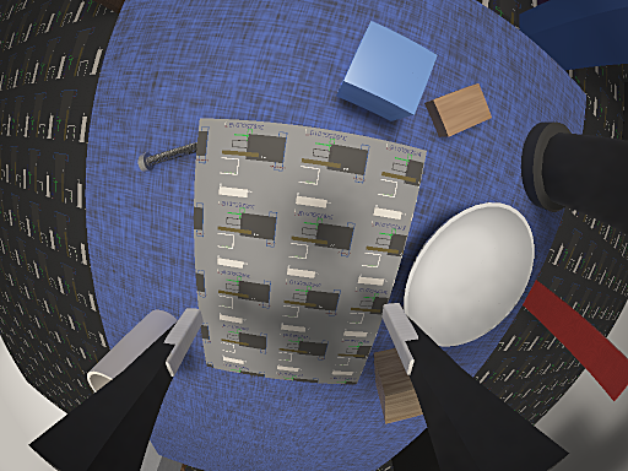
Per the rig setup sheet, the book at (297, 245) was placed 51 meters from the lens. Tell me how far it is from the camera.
It looks closer to 0.18 meters, so I'd double-check that 51 meters.
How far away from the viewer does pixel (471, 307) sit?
0.215 meters
